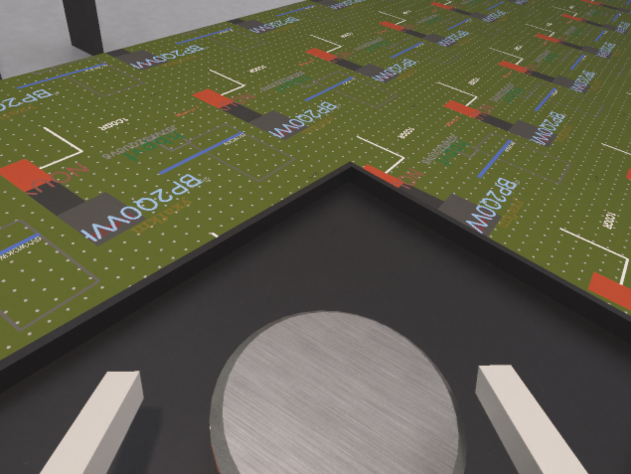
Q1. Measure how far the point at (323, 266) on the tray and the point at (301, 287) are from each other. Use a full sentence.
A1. Between the point at (323, 266) on the tray and the point at (301, 287), the distance is 20 millimeters.

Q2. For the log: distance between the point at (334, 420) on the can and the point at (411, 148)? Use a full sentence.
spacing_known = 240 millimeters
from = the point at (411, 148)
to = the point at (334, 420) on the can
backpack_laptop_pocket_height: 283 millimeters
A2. In the real scene, the point at (334, 420) on the can and the point at (411, 148) are separated by 240 millimeters, point to point.

